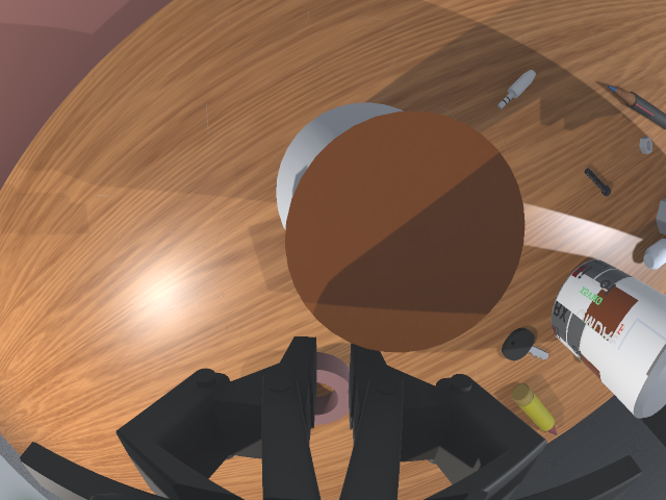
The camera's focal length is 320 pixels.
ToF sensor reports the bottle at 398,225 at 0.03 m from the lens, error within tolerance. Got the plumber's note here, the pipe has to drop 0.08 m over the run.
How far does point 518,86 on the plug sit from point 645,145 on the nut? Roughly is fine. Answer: 0.12 m
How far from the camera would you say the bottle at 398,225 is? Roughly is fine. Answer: Using the given value, 0.03 m.
